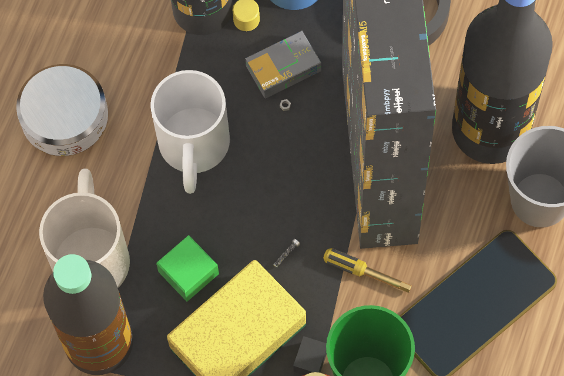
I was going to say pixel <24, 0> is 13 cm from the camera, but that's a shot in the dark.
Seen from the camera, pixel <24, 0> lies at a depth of 187 cm.
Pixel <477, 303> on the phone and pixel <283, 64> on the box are 30 cm apart.
